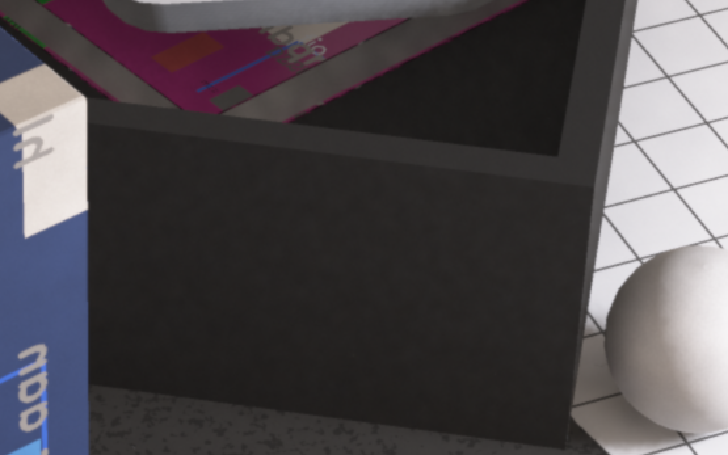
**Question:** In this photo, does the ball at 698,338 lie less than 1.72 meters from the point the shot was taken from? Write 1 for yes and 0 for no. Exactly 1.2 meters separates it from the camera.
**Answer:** 1

